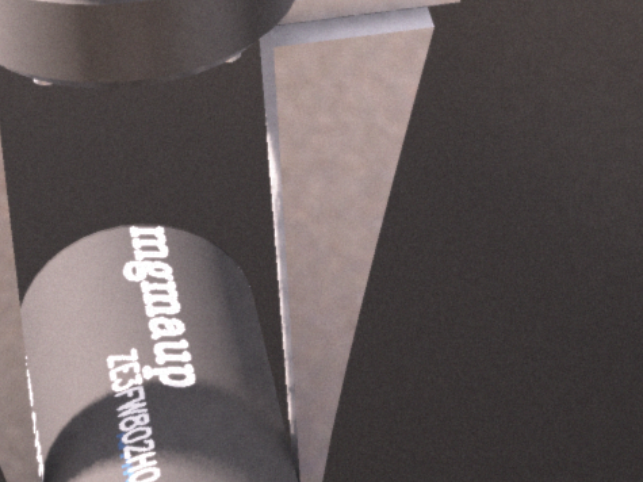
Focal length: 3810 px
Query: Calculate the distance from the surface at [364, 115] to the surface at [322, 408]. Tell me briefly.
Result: About 7 cm.
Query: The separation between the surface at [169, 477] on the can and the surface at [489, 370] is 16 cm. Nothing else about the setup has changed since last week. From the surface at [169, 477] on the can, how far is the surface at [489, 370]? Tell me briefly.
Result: It comes to 16 cm.
